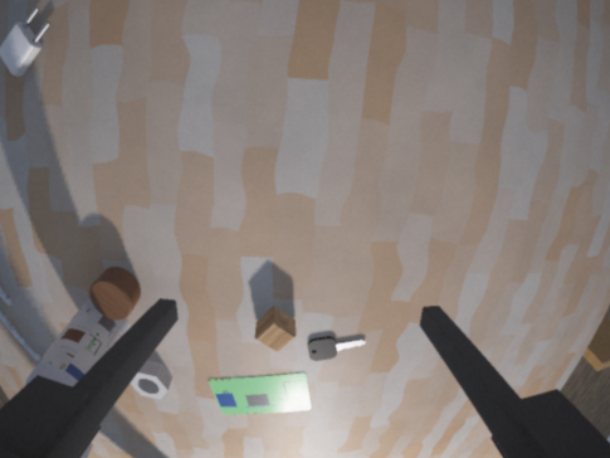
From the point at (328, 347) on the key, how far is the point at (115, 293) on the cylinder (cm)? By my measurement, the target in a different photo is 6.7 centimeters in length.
16.5
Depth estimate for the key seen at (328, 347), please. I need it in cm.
24.5
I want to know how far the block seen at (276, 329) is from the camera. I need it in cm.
21.3
